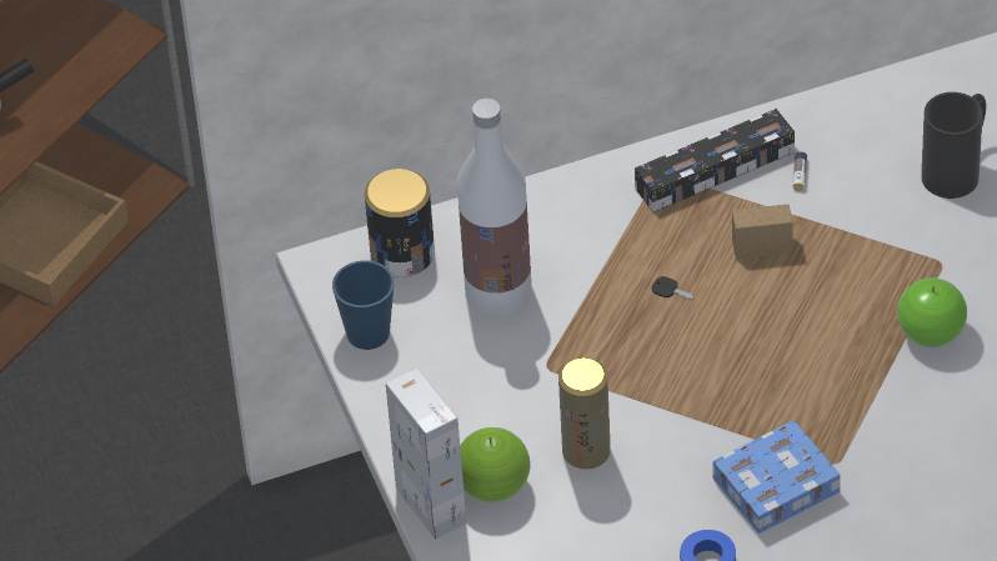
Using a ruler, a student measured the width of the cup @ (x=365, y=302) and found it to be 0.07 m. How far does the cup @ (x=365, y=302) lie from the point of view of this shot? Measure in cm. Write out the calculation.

Real size ~ 7.0 cm (given)
Opposite edges: (336, 302), (392, 307)
Size in pixels = sqrt((392 - 336)**2 + (307 - 302)**2) = 56 px
Focal length ~ 4160 px
Depth = focal length * real size / size in pixels = 4160 * 7.0 / 56 = 520.0 cm
